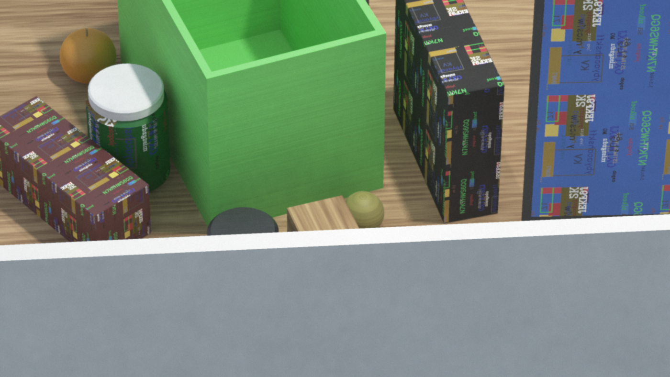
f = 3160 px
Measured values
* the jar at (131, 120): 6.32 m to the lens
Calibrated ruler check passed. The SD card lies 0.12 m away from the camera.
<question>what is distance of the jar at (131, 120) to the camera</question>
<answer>6.32 m</answer>
